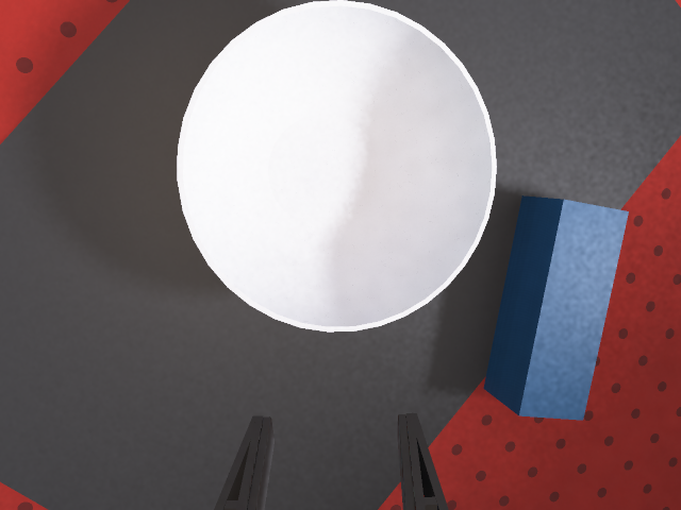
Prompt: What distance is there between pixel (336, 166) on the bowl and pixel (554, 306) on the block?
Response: 17.6 centimeters

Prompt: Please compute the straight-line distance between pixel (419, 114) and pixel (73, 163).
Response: 21.8 centimeters

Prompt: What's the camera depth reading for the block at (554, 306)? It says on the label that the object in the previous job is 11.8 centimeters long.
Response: 39.5 centimeters

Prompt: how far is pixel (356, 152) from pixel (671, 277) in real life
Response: 28.9 centimeters

